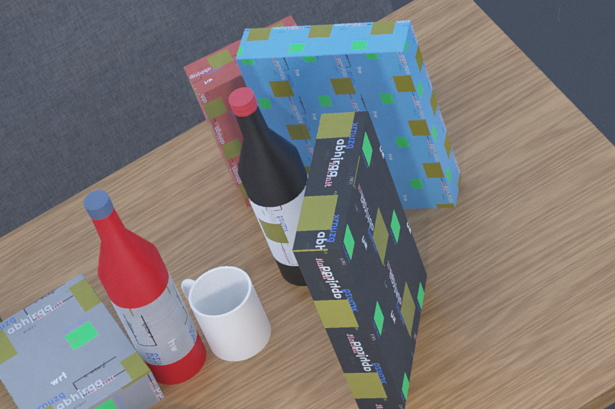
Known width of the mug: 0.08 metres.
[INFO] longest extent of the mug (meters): 0.12
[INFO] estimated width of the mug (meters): 0.08
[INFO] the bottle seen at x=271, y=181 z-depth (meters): 2.75
